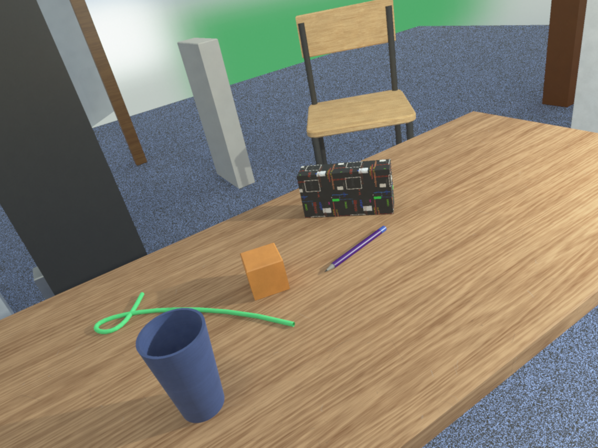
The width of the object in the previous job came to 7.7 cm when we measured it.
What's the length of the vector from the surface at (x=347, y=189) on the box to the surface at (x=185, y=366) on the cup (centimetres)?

43.8

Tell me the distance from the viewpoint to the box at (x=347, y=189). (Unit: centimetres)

76.3

